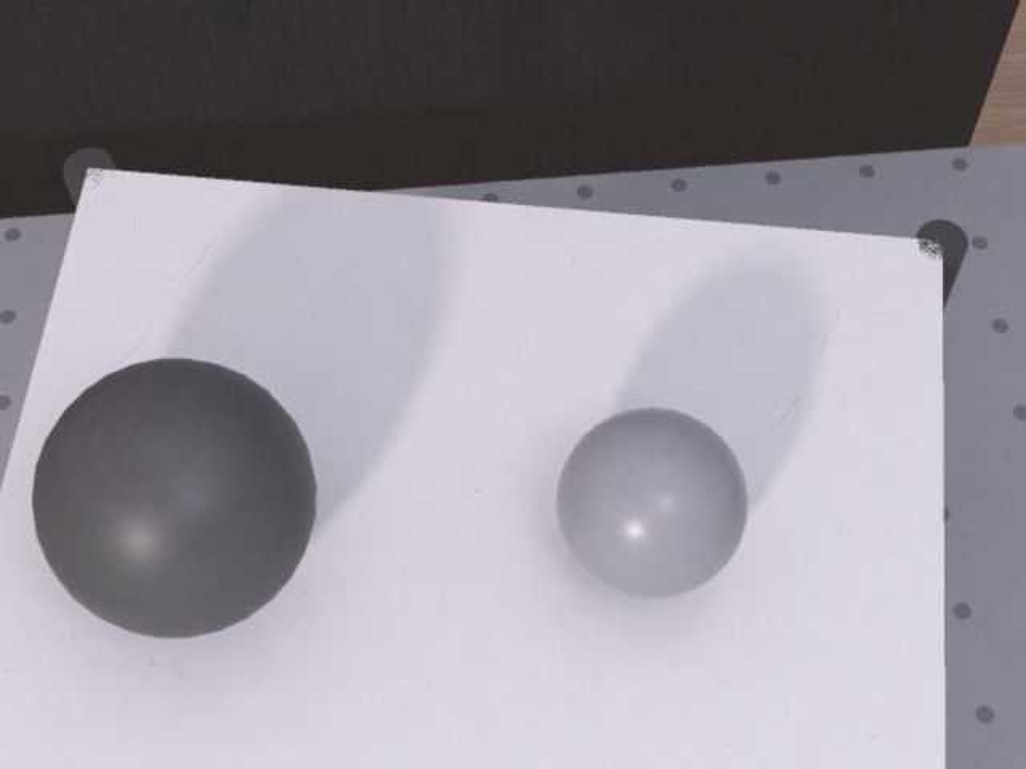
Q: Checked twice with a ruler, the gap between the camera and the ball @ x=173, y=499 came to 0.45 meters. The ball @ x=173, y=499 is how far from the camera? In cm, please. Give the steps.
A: Distance = 45.0 cm (your figure)
So the depth is 45.0 cm.
